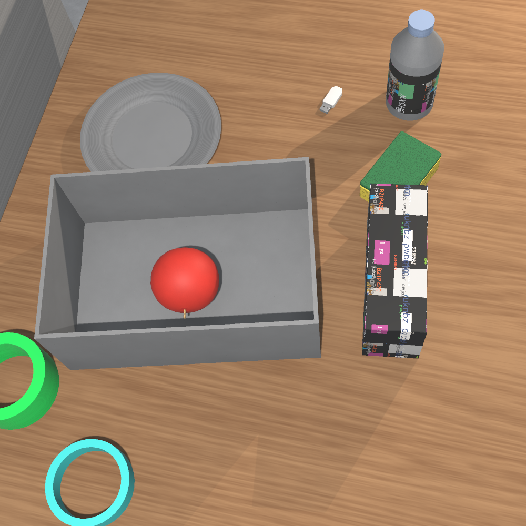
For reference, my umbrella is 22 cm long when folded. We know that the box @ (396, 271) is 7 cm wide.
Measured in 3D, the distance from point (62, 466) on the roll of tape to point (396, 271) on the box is 46 cm.
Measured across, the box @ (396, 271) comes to 7 cm.
